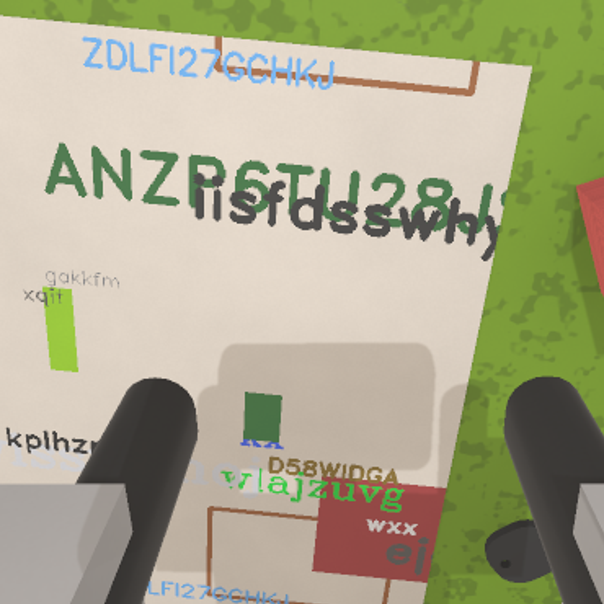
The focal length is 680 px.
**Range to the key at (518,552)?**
23.9cm

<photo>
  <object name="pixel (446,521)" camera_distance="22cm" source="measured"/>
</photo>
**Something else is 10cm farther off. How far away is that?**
32cm

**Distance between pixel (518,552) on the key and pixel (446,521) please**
2.5cm

